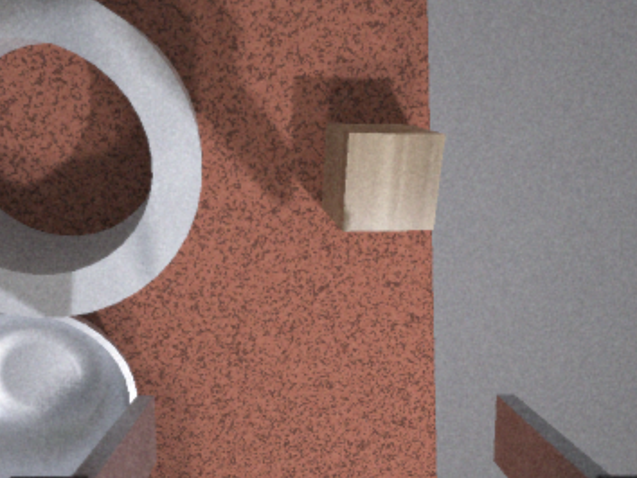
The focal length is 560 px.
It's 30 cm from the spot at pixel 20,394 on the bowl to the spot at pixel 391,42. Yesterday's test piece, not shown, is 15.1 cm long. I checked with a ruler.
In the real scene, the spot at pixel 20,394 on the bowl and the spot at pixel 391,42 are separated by 30 cm, point to point.
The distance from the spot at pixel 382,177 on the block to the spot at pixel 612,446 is 182 cm.
